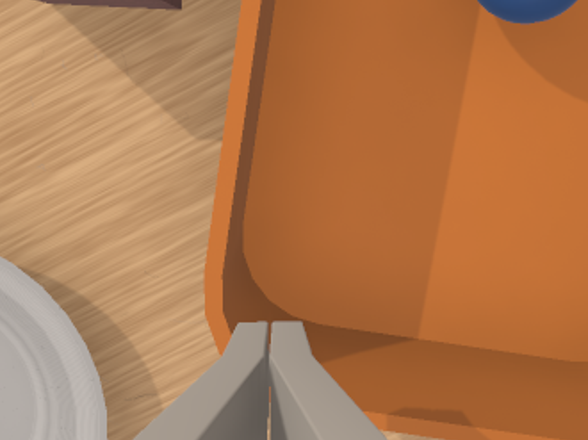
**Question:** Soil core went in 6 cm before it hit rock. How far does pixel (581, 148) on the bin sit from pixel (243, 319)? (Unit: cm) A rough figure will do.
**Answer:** 15

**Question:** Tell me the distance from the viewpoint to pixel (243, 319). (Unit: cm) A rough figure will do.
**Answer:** 21

